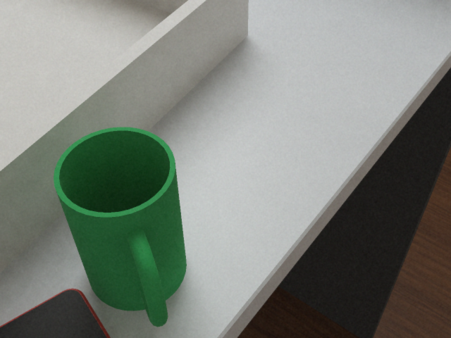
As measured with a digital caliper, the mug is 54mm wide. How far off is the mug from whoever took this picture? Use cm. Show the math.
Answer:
Physical size ~ 5.4 cm (your figure)
Endpoints: (71, 234), (181, 221)
Apparent size = sqrt((181 - 71)**2 + (234 - 221)**2) = 111 px
Focal length ~ 570 px
Depth = focal length * physical size / apparent size = 570 * 5.4 / 111 = 27.7 cm
